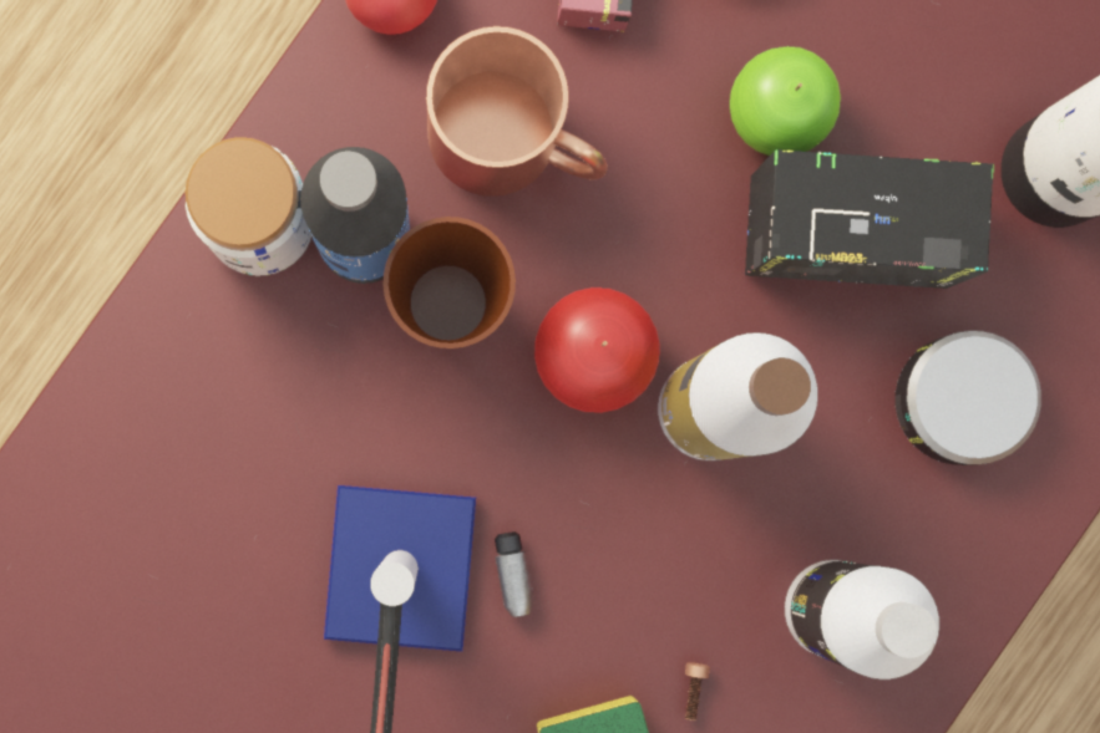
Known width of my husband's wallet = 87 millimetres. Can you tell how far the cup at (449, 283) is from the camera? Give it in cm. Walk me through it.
Real span ≈ 7.9 cm
Endpoints: (384, 282), (515, 282)
Apparent span = 515 - 384 = 131 px
Focal length ≈ 1510 px
Depth = focal length · real span / apparent span = 1510 · 7.9 / 131 = 91.1 cm
